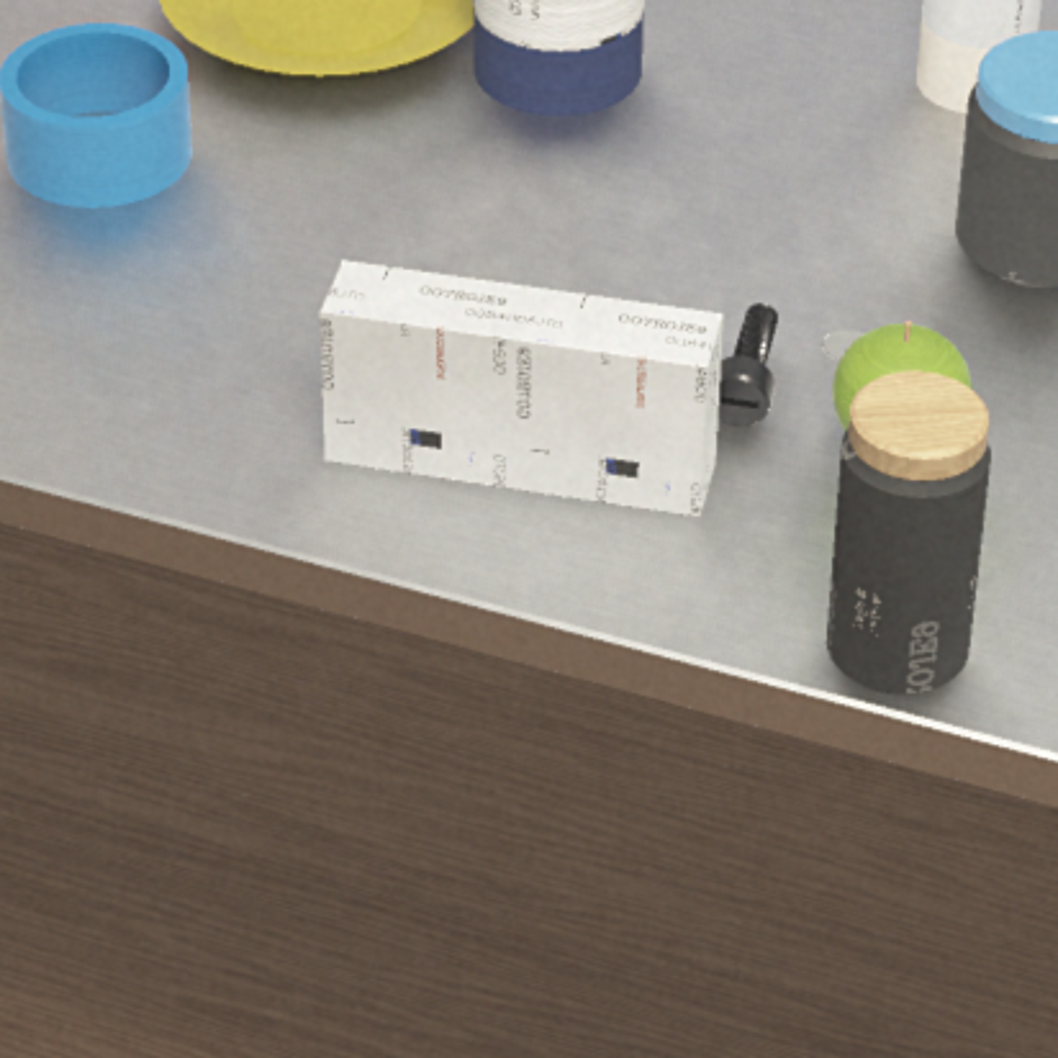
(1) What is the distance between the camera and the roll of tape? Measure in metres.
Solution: 1.78
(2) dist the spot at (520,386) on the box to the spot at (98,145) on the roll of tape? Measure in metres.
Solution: 0.3
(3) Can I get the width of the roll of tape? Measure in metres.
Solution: 0.09
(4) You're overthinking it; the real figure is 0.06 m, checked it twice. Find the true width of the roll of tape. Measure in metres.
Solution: 0.06
